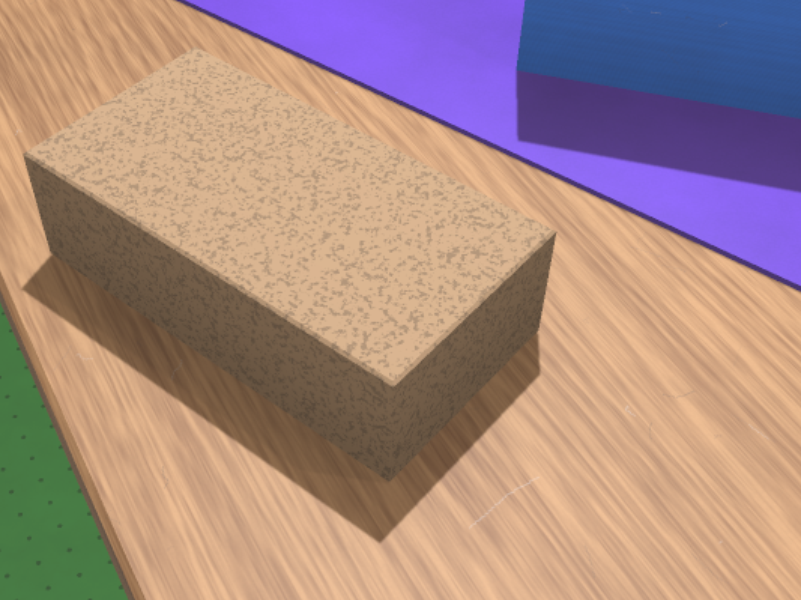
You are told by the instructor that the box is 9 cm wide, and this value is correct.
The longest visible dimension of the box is 16 cm.
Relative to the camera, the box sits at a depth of 34 cm.
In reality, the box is 9 cm wide.
